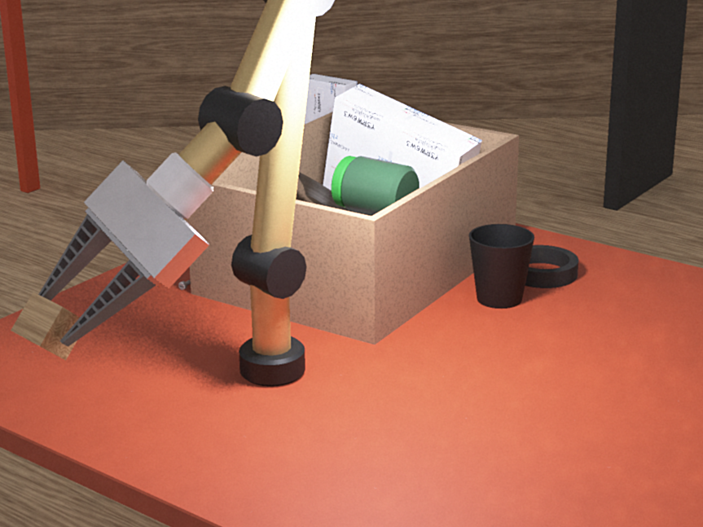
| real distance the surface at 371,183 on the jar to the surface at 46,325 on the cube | 0.5 meters |
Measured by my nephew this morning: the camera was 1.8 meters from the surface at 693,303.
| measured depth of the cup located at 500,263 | 1.8 meters |
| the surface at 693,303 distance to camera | 1.8 meters |
